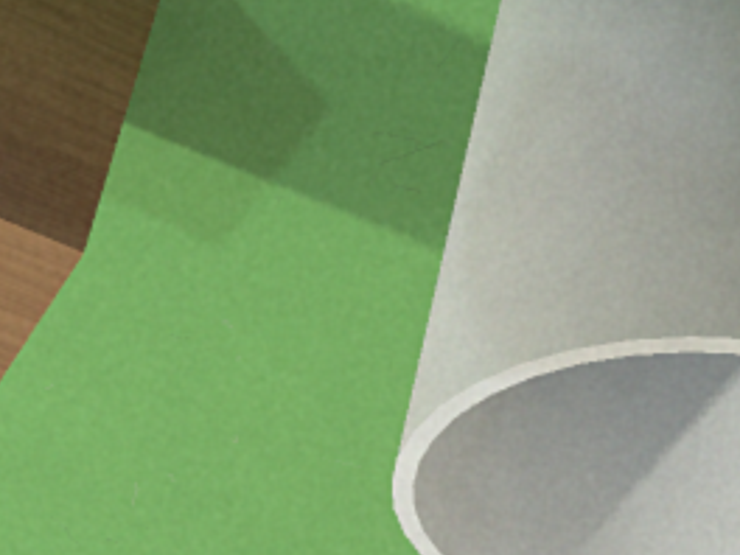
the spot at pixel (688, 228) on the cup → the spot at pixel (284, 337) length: 7.8 in
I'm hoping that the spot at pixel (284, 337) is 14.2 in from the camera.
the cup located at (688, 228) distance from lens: 7.2 in
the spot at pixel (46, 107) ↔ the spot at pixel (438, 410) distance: 3.5 in
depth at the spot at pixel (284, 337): 14.5 in
